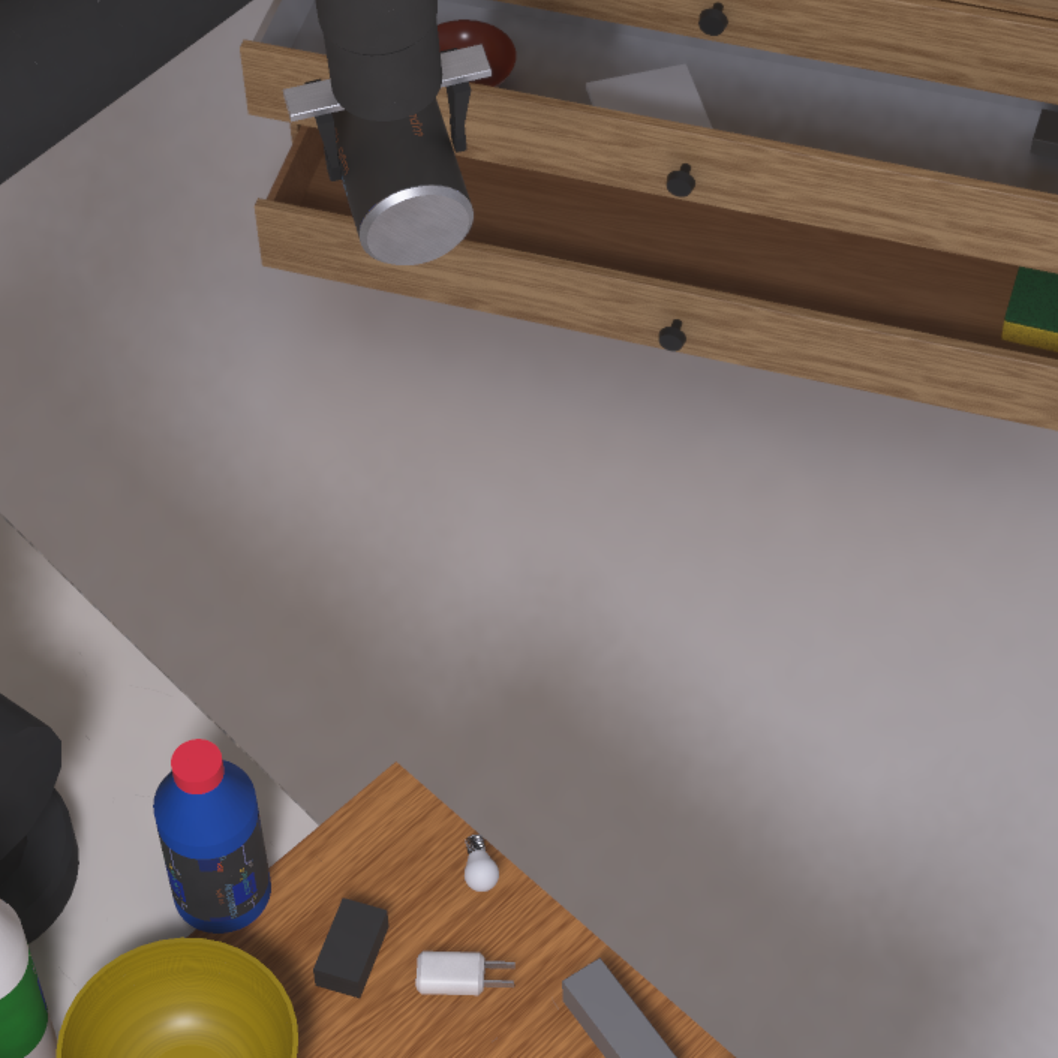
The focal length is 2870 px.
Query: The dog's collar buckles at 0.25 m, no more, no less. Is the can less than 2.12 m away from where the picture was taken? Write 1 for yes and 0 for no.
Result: 1
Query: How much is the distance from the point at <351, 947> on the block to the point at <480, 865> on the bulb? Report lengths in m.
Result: That's roughly 0.1 m.
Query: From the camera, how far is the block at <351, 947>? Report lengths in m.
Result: Its depth is about 1.75 m.
